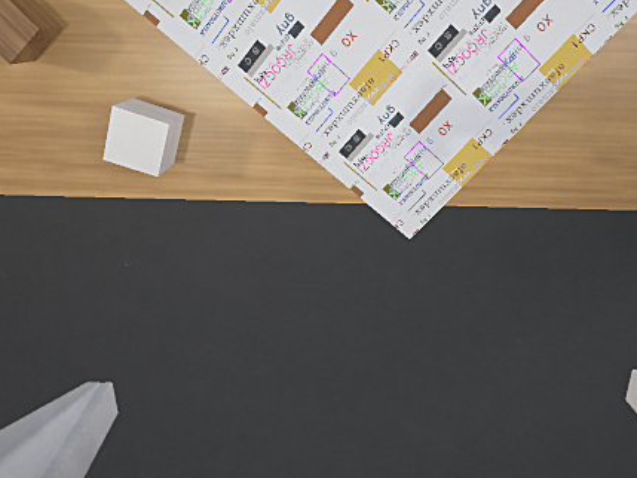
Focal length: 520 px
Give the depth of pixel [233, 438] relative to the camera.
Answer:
About 0.429 metres.
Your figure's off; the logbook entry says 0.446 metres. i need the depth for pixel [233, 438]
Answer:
0.446 metres.
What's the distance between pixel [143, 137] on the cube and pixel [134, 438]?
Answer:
About 0.272 metres.
